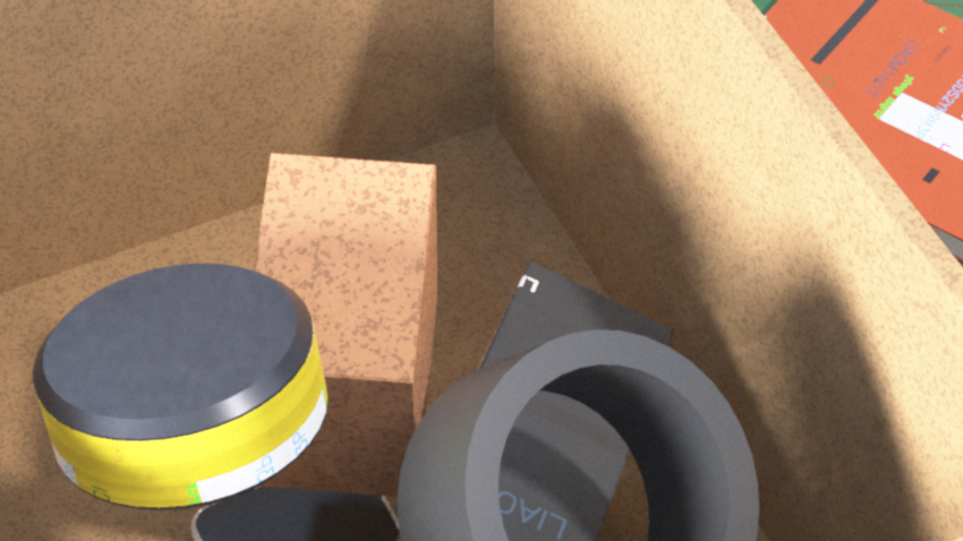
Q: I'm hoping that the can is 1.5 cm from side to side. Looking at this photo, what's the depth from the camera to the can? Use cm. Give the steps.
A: Actual size ~ 8.3 cm
Edge pixels: (46, 425), (317, 348)
Size in the image = sqrt((317 - 46)**2 + (425 - 348)**2) = 282 px
Focal length ~ 2210 px
Depth = focal length * actual size / size in the image = 2210 * 8.3 / 282 = 65.0 cm
